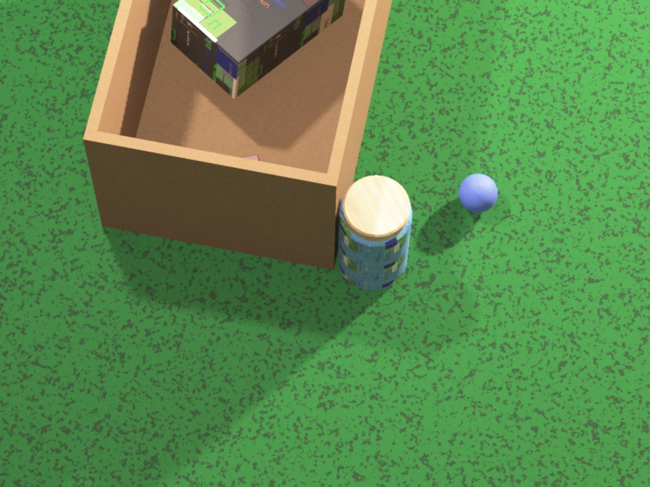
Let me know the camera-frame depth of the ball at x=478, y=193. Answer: 235 cm.
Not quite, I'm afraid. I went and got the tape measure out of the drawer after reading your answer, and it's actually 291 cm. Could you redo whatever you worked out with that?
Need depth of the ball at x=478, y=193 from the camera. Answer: It's 291 cm, as stated.
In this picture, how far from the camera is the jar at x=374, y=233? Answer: That's 274 cm.
